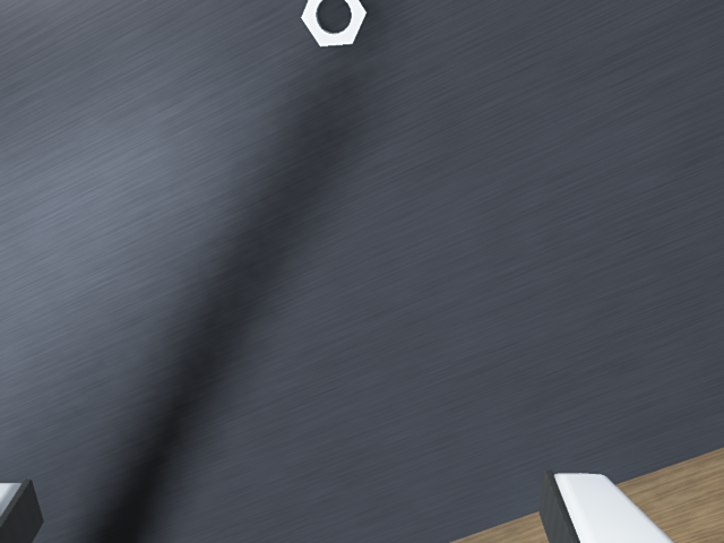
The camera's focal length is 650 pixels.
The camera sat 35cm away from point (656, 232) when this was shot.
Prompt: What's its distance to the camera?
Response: 35cm

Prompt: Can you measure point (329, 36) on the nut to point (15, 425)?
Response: 30cm

